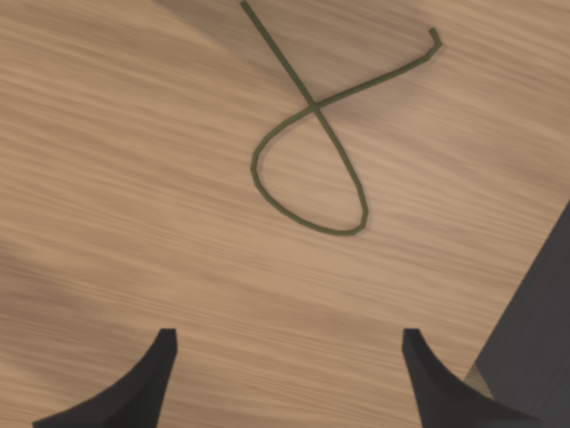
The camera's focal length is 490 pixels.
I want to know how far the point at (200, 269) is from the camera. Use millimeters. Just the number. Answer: 329
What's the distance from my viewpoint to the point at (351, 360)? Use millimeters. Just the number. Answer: 360
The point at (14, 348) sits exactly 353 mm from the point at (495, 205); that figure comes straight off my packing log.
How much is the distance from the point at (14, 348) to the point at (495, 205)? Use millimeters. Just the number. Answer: 353
